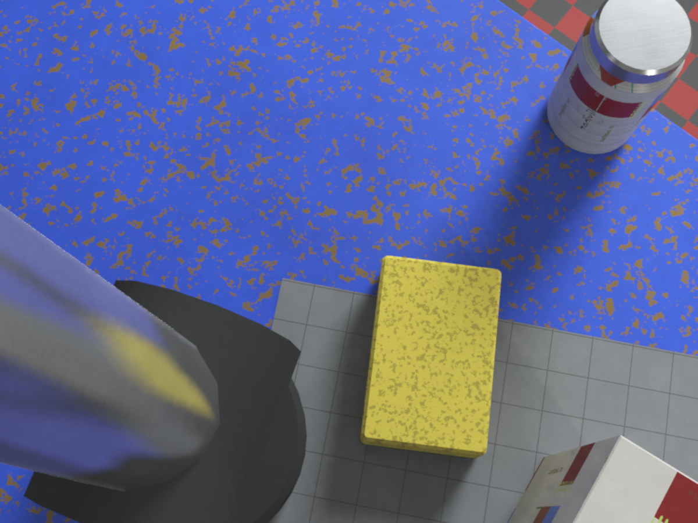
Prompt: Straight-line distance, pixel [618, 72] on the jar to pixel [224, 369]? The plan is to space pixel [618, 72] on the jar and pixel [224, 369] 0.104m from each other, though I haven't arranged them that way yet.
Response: 0.278m

